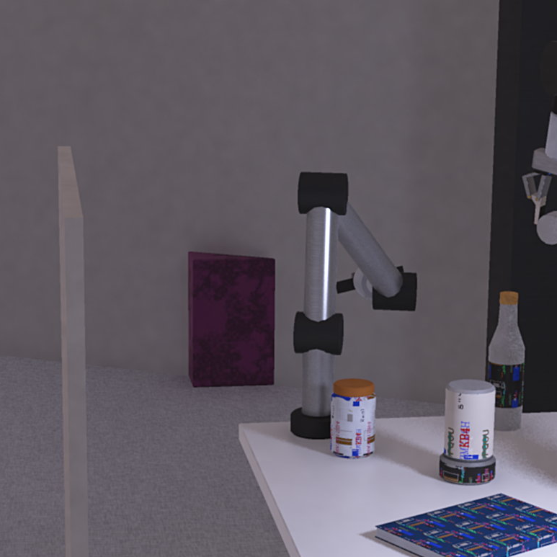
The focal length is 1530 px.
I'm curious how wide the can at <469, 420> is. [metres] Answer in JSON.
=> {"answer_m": 0.07}
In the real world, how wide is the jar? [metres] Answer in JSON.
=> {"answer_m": 0.07}
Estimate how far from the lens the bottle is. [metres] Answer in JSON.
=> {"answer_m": 2.55}
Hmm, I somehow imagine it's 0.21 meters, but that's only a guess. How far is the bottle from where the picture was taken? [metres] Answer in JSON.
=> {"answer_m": 2.55}
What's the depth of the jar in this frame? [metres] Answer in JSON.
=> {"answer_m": 2.39}
